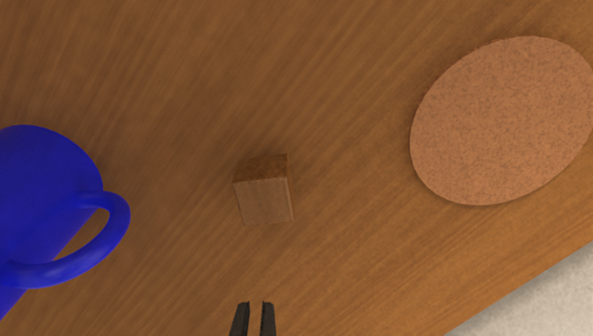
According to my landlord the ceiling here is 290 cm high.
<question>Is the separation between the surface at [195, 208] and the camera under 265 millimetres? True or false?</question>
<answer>true</answer>
